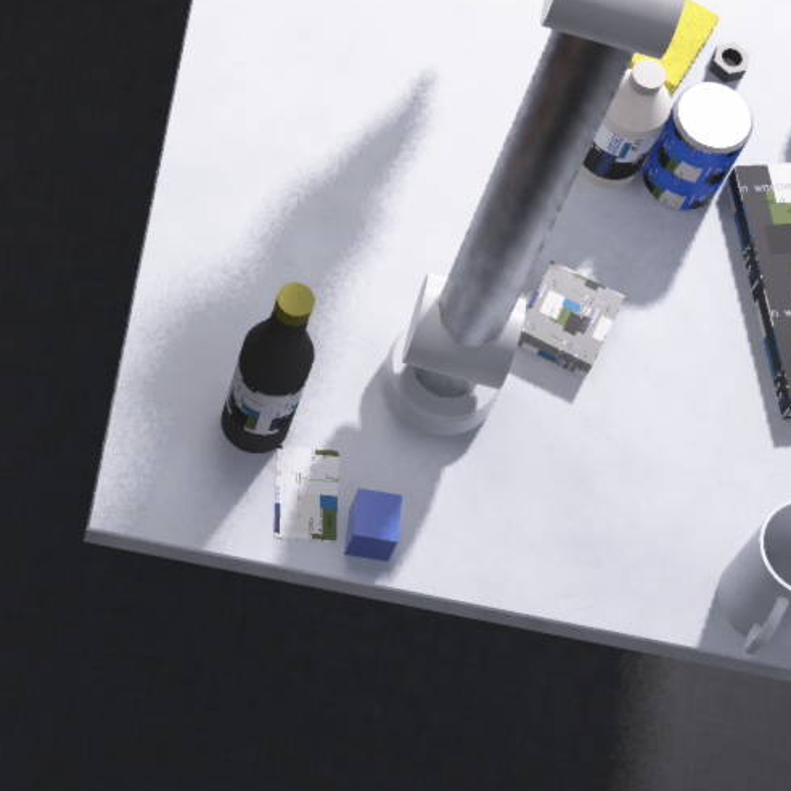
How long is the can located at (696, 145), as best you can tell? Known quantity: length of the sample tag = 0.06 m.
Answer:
approx. 0.12 m
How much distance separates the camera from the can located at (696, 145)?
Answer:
approx. 2.28 m
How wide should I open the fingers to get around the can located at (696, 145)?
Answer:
approx. 0.07 m
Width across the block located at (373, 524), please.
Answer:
approx. 0.04 m
